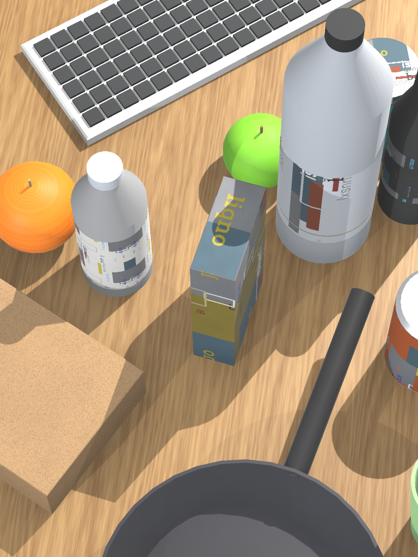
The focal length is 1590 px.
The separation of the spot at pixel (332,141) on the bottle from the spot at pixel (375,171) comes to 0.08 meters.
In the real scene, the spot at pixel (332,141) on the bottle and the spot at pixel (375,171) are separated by 0.08 meters, point to point.
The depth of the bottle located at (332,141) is 1.07 meters.
